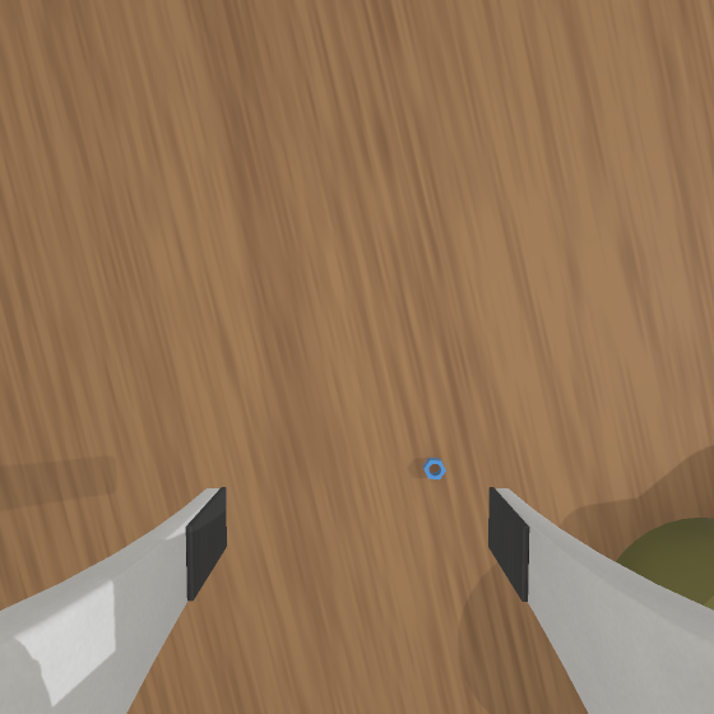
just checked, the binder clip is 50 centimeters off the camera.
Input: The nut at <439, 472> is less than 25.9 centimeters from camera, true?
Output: yes
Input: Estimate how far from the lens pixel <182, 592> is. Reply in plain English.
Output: It's 9.3 centimeters away.
